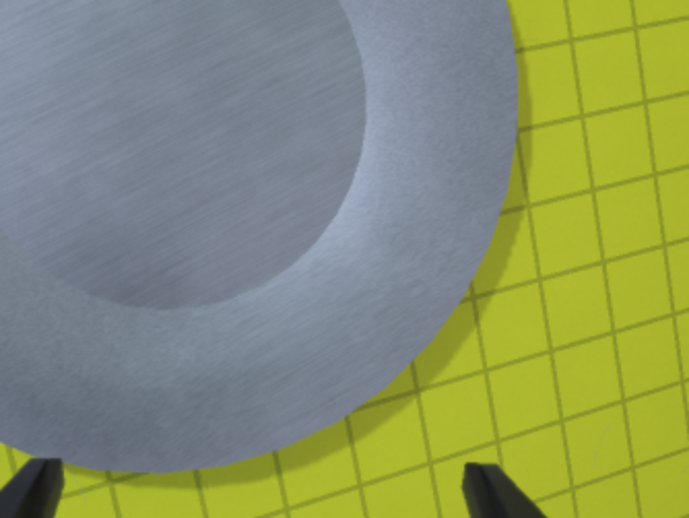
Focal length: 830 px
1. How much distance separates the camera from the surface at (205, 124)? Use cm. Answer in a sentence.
It's about 24.6 centimeters away.
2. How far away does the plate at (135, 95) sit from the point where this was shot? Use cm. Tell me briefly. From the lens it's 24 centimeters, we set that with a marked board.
24 centimeters from the camera.
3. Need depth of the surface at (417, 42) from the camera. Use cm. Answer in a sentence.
The camera is 26.3 centimeters from the surface at (417, 42).
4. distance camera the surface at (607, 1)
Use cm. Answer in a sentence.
That's 29.7 centimeters.
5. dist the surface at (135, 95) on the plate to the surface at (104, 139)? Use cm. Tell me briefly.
Straight line: 1.6 centimeters.
